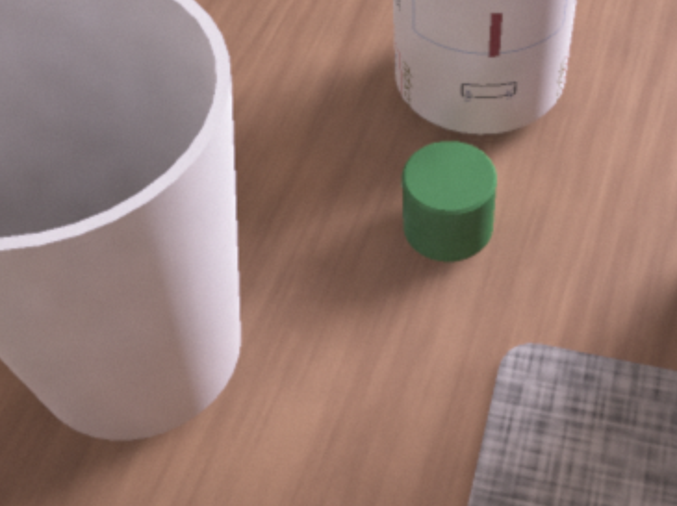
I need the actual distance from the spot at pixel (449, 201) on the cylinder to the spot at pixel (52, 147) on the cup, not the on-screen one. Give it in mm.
113
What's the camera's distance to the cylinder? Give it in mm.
324
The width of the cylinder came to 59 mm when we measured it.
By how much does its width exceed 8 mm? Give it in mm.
51
